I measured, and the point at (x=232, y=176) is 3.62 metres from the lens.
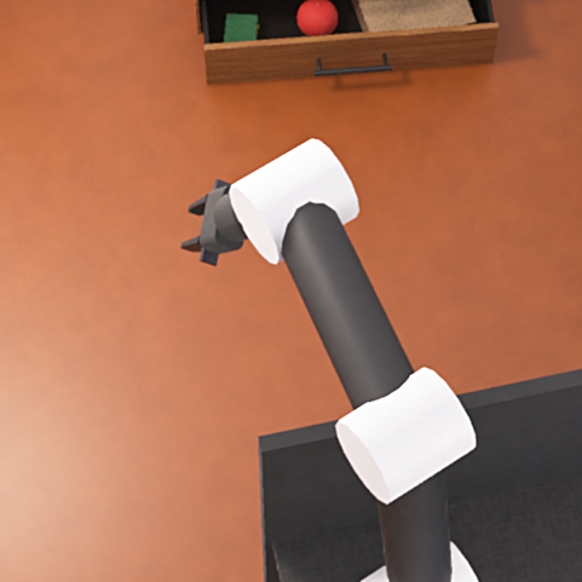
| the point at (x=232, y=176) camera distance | 3.62 metres |
